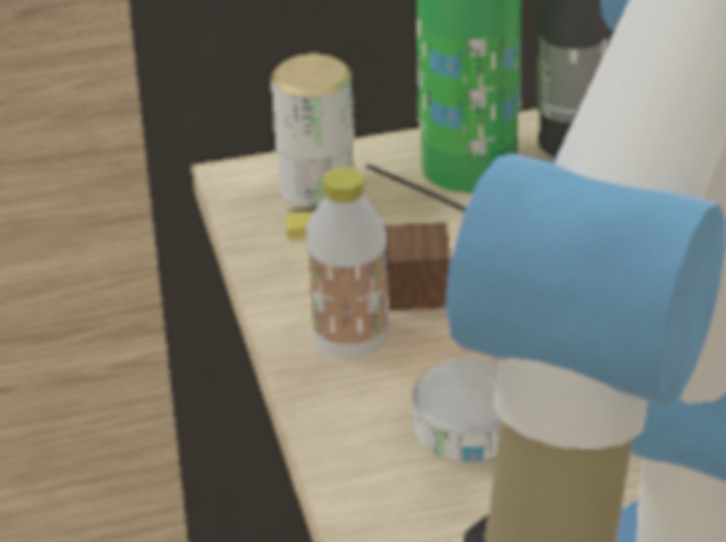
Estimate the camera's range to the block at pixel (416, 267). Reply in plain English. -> In camera coordinates, the block at pixel (416, 267) has a depth of 1.549 m.
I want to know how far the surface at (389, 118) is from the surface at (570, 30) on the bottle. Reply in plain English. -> The vector from the surface at (570, 30) on the bottle to the surface at (389, 118) has a length of 0.49 m.
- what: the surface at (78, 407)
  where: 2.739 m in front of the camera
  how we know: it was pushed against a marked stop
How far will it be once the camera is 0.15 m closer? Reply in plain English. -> Going by the figure you gave, it's 2.589 m.
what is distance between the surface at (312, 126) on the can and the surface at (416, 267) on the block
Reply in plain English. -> A straight line from the surface at (312, 126) on the can to the surface at (416, 267) on the block would be 0.172 m long.
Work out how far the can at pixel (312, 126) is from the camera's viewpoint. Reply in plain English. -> Relative to the camera, the can at pixel (312, 126) sits at a depth of 1.64 m.
